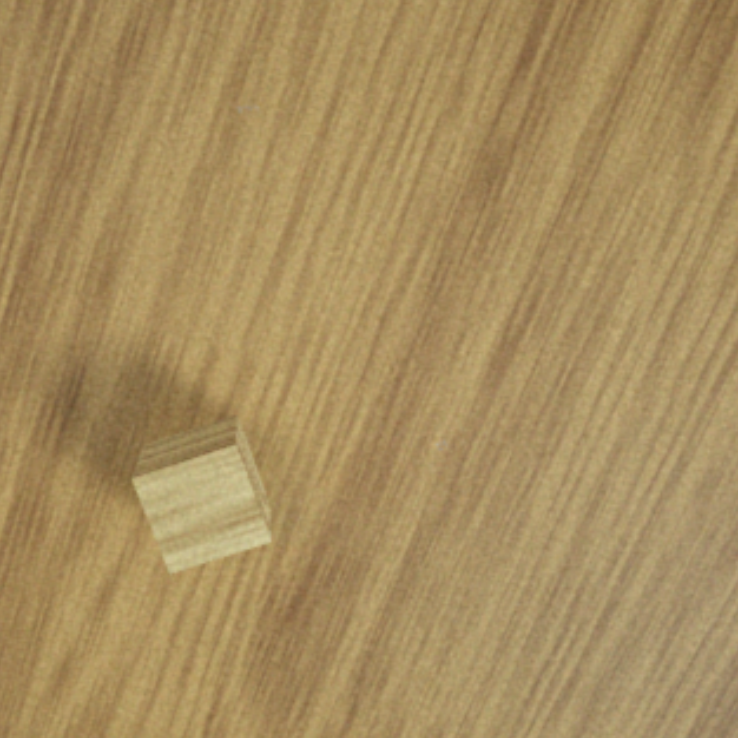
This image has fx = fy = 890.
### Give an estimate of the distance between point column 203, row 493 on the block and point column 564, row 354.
3.9 inches

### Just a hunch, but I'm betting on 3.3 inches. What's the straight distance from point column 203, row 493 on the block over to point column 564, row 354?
3.9 inches

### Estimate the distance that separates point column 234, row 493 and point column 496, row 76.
4.6 inches

